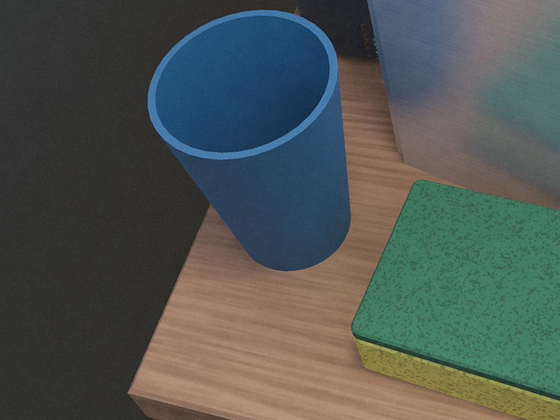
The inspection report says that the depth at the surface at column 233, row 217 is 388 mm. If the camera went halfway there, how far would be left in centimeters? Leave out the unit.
19.4
